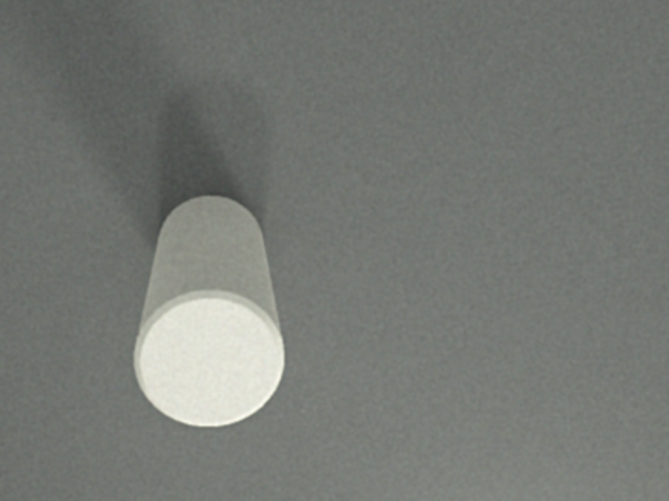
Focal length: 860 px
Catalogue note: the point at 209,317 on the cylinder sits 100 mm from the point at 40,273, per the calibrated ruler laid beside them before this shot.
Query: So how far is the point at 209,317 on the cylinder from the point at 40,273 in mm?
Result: 100 mm
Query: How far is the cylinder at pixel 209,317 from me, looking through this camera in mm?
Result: ~176 mm
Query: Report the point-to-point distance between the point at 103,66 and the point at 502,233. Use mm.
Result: ~130 mm
